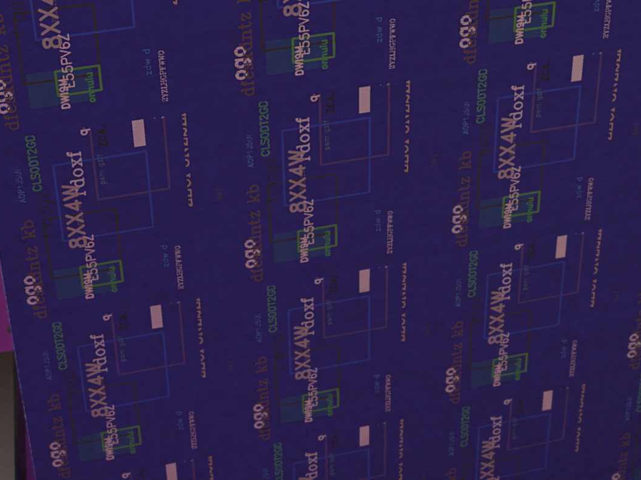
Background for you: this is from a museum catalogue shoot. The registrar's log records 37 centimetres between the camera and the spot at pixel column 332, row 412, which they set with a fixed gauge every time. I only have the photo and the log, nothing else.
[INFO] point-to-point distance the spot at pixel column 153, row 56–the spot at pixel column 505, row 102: 7.6 centimetres.
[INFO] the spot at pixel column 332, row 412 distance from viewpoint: 37 centimetres.
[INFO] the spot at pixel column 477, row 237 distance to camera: 35.1 centimetres.
